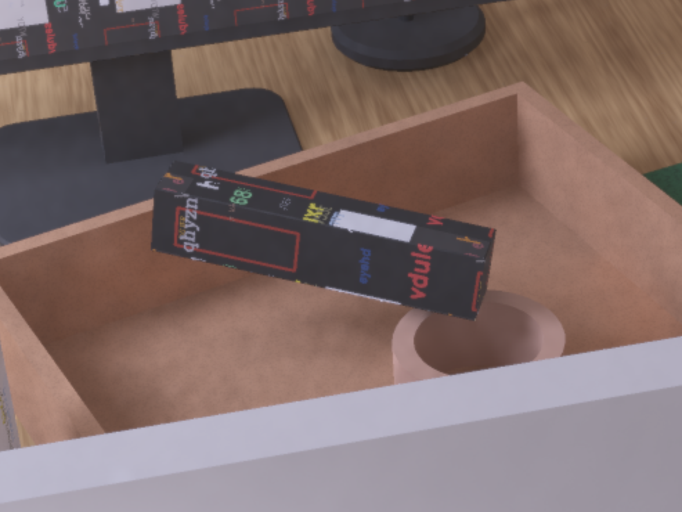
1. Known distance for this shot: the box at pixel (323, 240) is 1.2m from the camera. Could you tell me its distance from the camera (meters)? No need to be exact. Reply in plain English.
1.2m from the camera.
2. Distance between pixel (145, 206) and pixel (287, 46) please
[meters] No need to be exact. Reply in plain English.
I get 0.4m.
